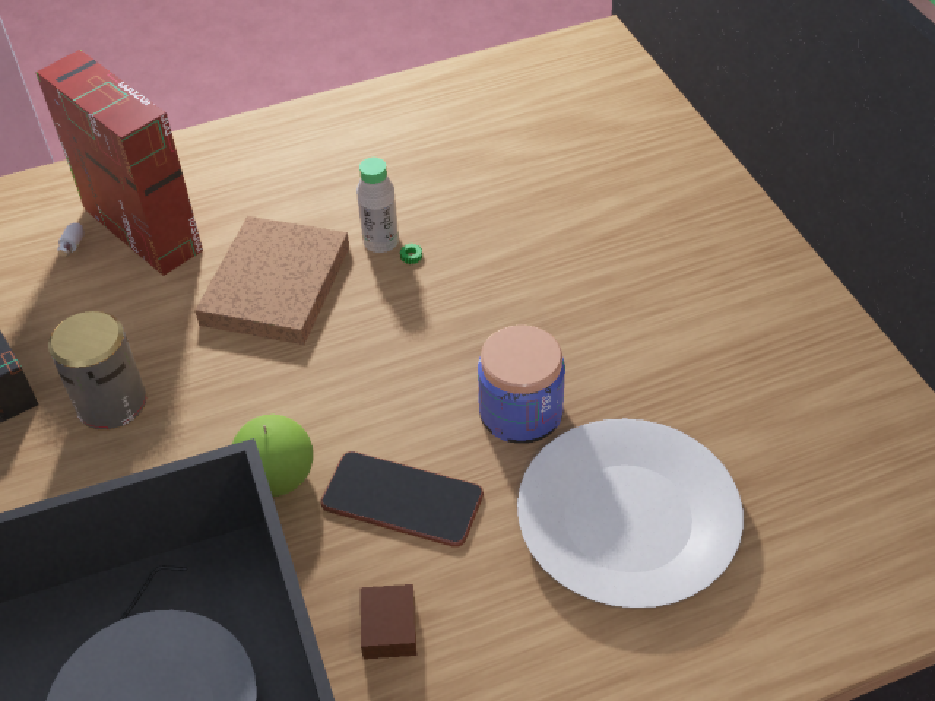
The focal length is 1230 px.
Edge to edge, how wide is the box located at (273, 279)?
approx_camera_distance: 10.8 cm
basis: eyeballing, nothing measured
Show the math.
Distance ≈ 138.4 cm
Opposite edges: (219, 268), (329, 289)
Apparent size = √((329 − 219)² + (289 − 268)²) = 112 px
Real size = distance × apparent size ÷ focal length = 138.4 × 112 ÷ 1230 = 12.6 cm
